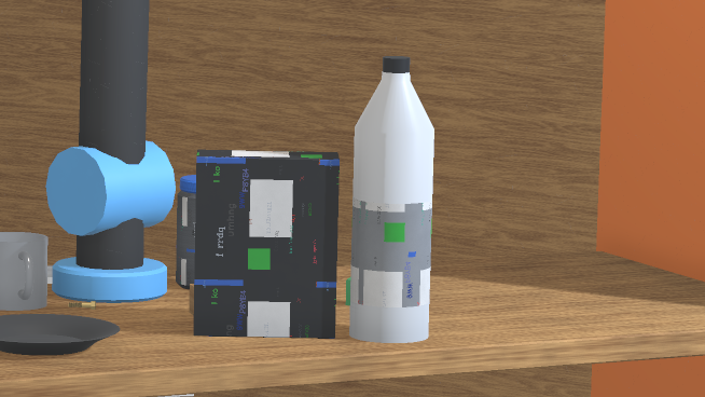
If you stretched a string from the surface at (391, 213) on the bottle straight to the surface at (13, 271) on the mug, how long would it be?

0.46 m.

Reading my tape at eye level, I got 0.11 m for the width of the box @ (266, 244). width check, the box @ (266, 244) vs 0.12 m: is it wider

Nope.

